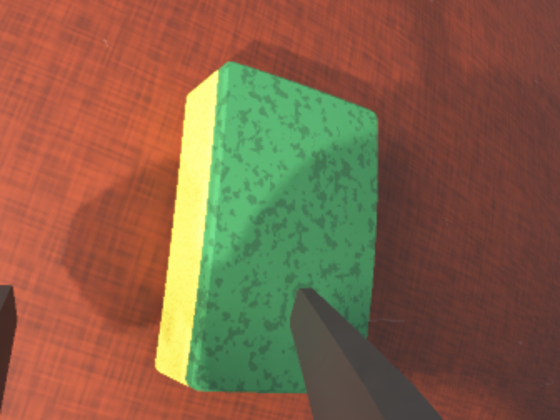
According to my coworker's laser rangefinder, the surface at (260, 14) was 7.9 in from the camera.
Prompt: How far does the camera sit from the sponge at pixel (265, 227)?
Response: 5.8 in from the camera.

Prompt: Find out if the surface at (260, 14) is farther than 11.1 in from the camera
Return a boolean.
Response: false

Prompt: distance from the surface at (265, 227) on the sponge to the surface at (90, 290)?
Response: 2.3 in

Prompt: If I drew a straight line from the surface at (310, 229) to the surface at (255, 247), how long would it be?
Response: I get 0.8 in.

